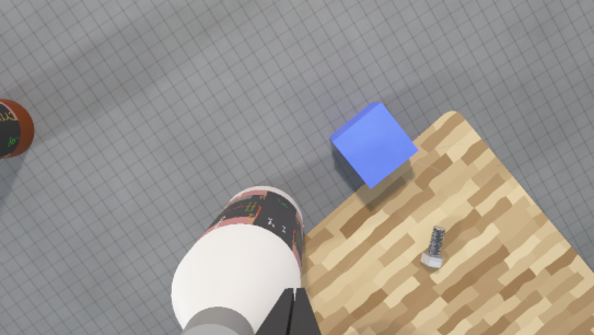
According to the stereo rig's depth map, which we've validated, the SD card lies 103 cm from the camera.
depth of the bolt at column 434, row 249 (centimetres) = 31
